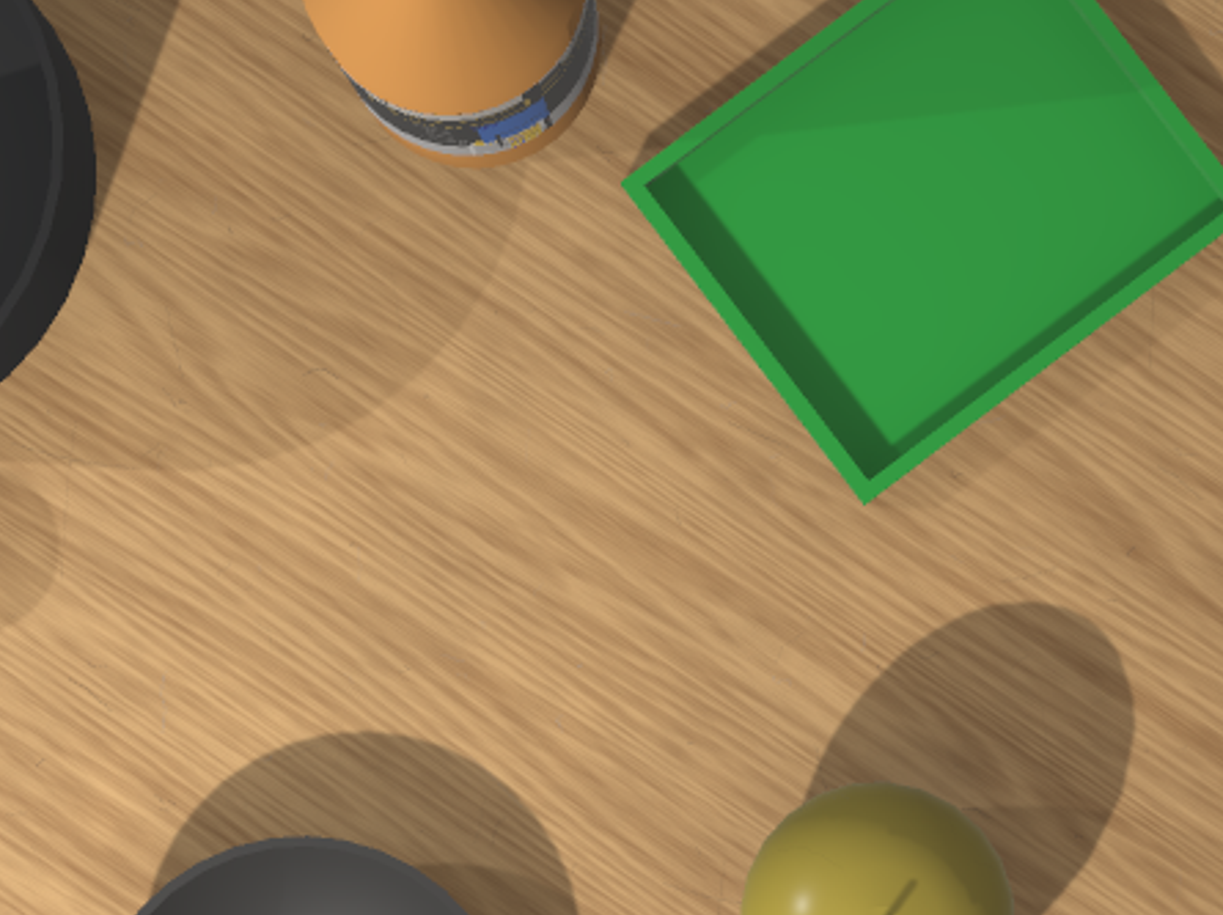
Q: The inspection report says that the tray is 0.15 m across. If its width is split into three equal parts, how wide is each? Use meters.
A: It works out to 0.05 m.
